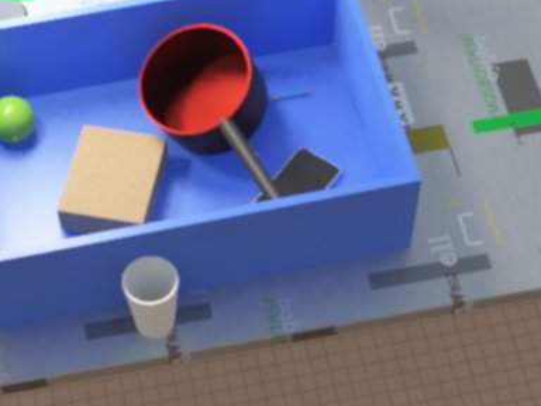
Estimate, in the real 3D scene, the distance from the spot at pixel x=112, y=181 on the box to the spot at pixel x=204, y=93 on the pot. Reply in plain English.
A straight line from the spot at pixel x=112, y=181 on the box to the spot at pixel x=204, y=93 on the pot would be 0.21 metres long.
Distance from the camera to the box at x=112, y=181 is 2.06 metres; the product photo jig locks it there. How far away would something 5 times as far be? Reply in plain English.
Going by the figure you gave, it's 10.3 metres.
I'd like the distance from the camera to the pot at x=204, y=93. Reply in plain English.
The distance from the camera to the pot at x=204, y=93 is 2.17 metres.
